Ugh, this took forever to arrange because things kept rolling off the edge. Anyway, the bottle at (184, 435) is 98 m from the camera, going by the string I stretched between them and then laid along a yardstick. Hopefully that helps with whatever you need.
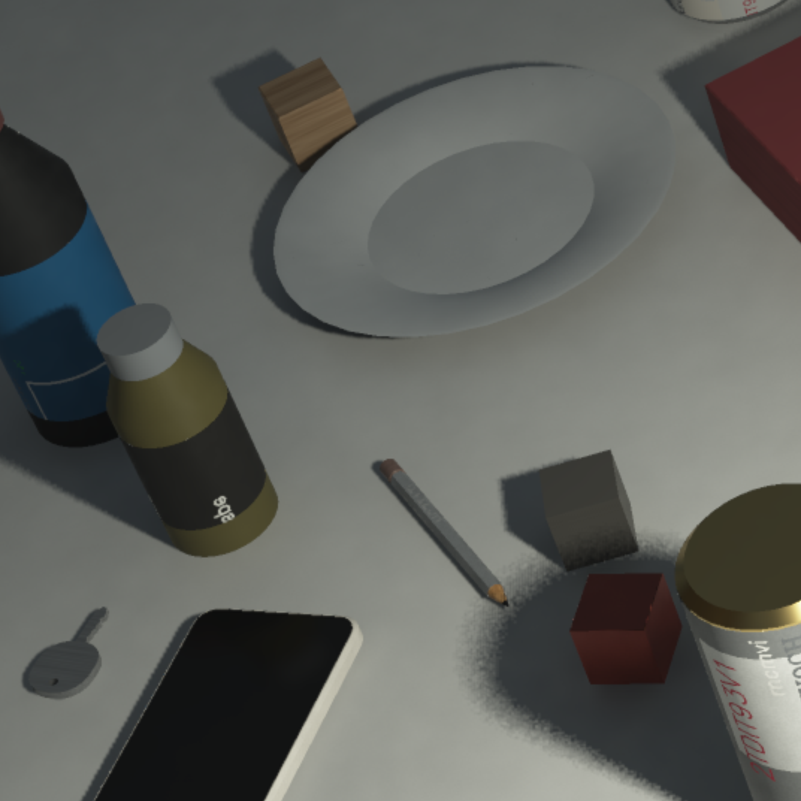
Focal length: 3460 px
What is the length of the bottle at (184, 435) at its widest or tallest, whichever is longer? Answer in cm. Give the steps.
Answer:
98 m can't be right, so I'll go by the picture.
Distance ≈ 134.0 cm
Edges: (122, 310), (241, 548)
Size in the image = sqrt((241 - 122)^2 + (548 - 310)^2) = 266 px
Physical size = distance * size in the image / focal length = 134.0 * 266 / 3460 = 10.3 cm
